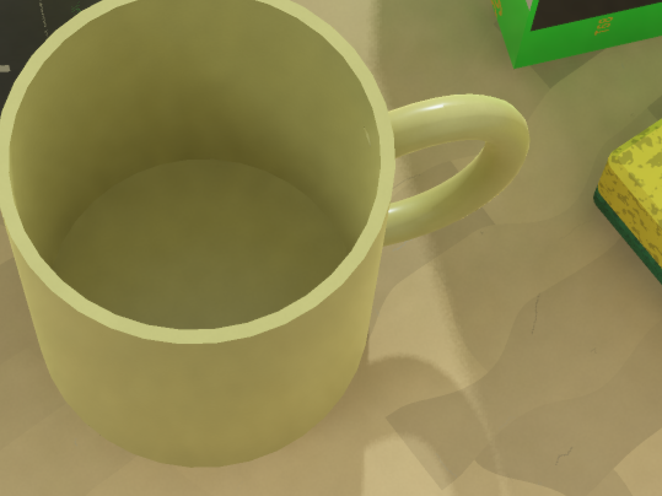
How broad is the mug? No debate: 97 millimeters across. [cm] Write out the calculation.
Actual size = 9.7 cm (from the question)
No estimate is needed, so the answer is 9.7 cm.
